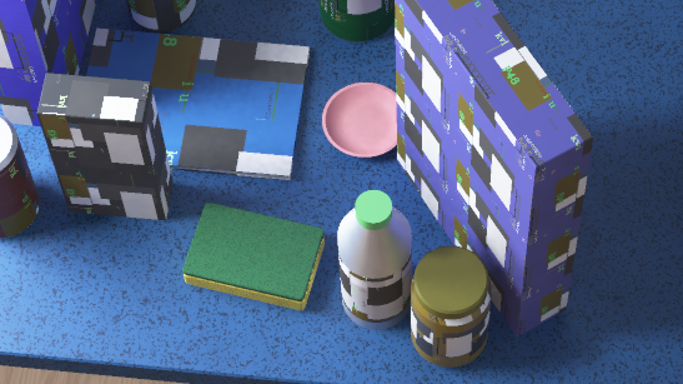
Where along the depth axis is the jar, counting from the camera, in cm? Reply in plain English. The distance from the camera to the jar is 160 cm.
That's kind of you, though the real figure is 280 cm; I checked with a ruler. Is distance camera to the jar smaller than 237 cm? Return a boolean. False
